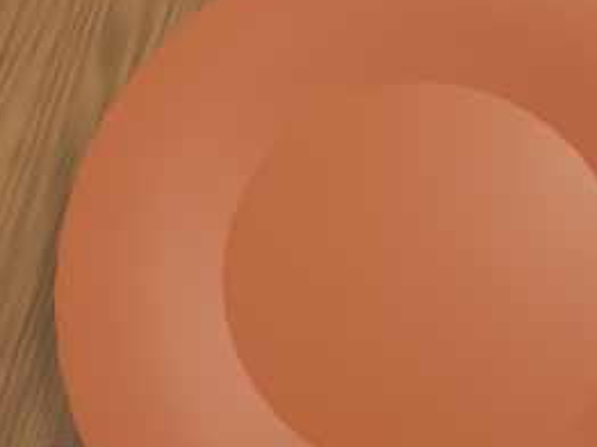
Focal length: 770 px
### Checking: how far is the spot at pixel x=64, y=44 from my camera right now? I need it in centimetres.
Approximately 30.5 centimeters.

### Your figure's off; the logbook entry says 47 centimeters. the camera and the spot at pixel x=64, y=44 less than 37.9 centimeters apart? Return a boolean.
False

